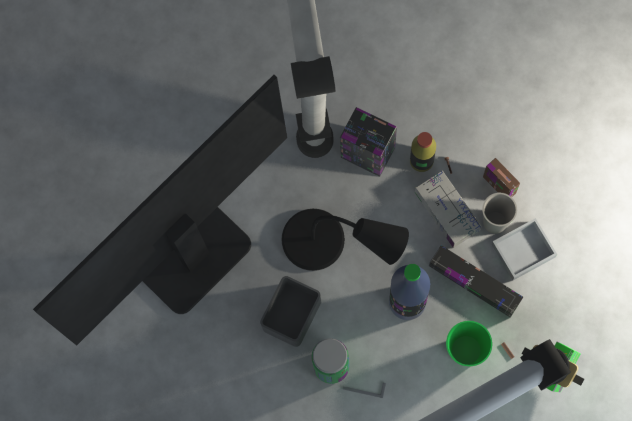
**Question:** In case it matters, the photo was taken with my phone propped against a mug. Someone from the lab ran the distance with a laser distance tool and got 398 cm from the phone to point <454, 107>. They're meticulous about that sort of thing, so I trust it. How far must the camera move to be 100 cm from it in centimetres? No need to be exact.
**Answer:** 298

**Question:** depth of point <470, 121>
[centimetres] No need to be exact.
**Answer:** 397

